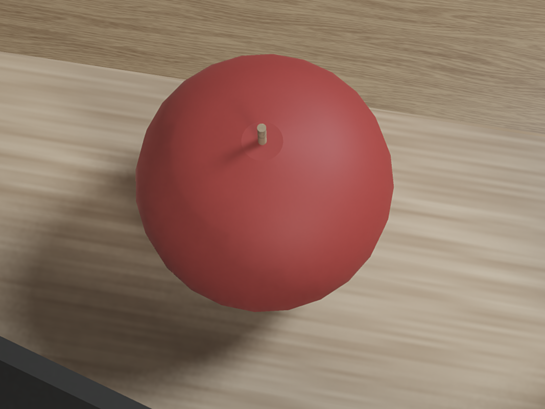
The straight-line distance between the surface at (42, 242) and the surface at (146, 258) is 4 cm.
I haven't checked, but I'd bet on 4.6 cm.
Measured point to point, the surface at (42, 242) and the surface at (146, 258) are 4 cm apart.
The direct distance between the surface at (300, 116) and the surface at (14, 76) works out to 14.3 cm.
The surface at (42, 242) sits 32.5 cm from the camera.
